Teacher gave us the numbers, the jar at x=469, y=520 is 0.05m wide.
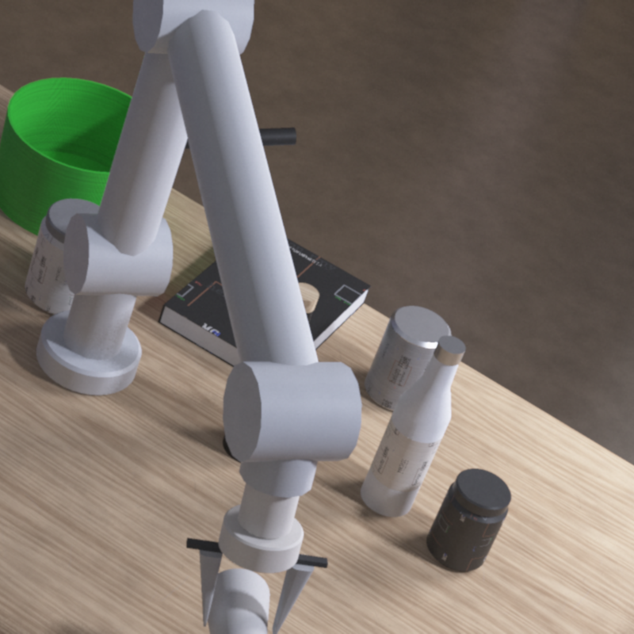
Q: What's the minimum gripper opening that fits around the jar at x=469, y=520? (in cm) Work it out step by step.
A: Physical size ≈ 5.0 cm (given)
So the width is 5.0 cm.
